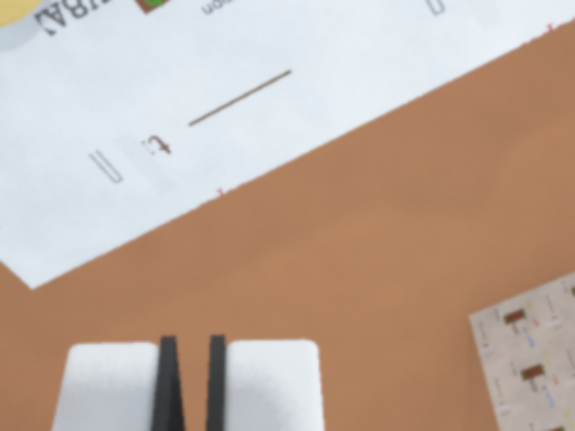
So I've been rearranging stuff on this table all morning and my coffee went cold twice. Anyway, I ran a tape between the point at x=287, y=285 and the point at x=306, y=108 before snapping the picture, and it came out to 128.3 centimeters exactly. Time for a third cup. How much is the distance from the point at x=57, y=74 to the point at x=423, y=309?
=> Around 143.7 centimeters.
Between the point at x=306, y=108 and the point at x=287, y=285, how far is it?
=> 128.3 centimeters.
